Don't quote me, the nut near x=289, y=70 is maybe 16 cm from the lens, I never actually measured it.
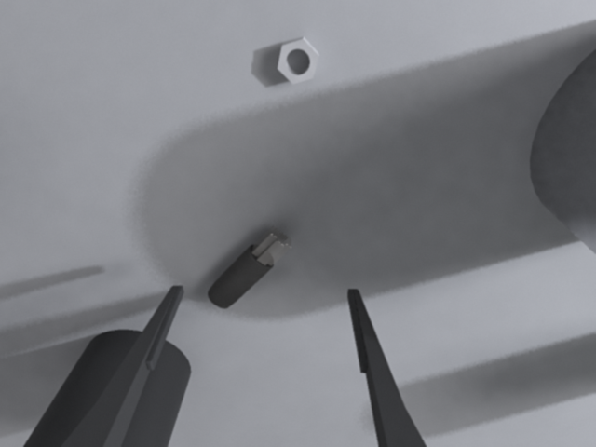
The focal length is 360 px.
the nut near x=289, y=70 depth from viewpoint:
13 cm
